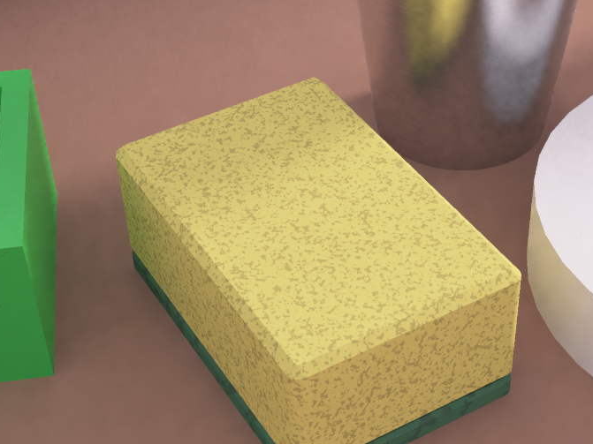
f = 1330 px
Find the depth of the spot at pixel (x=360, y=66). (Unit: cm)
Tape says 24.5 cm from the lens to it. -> 24.5
